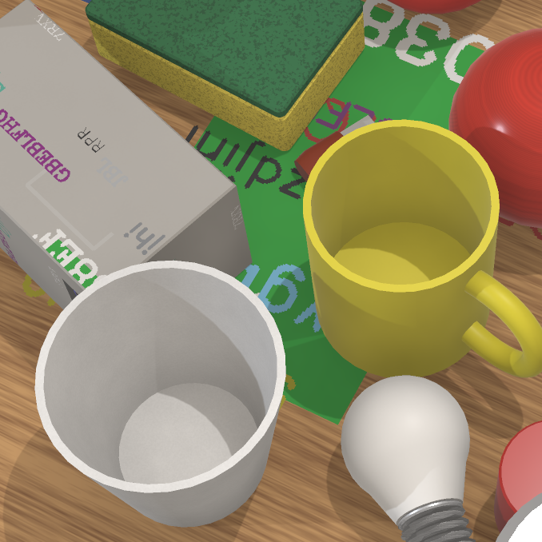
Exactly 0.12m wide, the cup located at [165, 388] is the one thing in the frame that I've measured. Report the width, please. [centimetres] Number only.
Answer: 12
